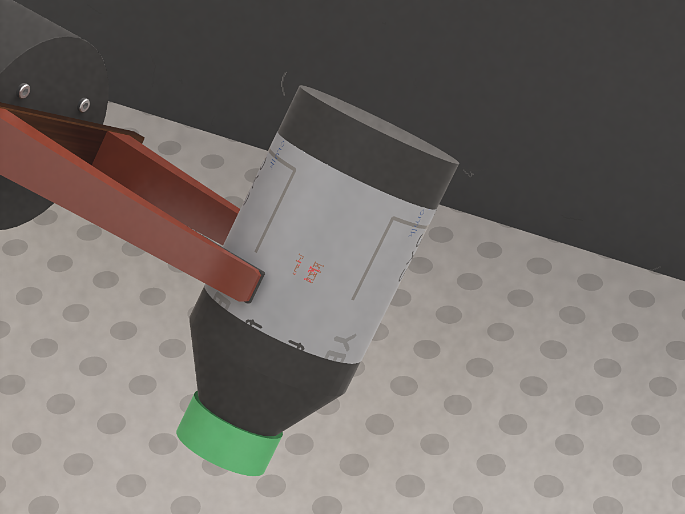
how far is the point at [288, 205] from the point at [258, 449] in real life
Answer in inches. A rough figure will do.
~3 inches
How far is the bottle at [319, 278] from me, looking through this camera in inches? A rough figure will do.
~17 inches
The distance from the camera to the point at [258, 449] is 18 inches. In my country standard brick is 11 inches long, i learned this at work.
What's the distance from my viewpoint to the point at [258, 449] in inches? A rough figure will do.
18 inches
